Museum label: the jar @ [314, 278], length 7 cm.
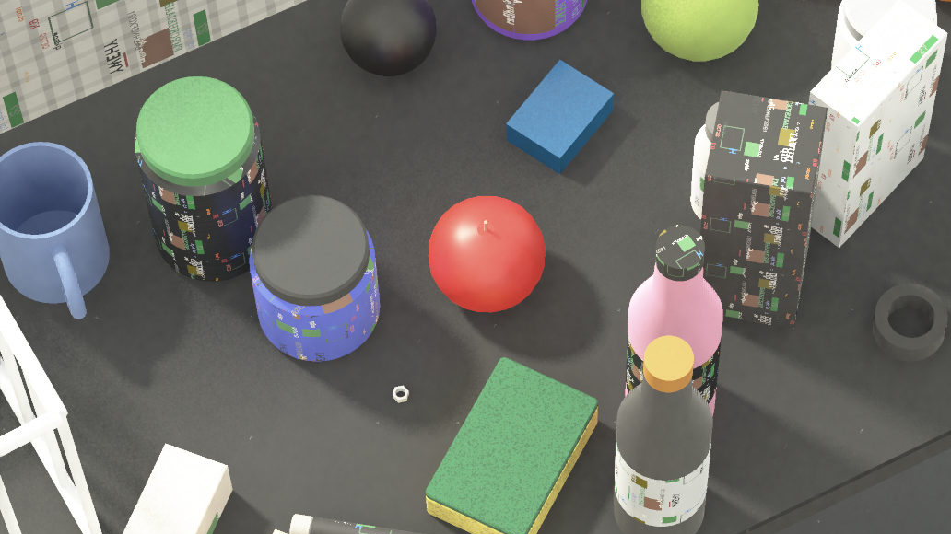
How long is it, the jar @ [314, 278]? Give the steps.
True size = 7.0 cm (from the question)
So the length is 7.0 cm.
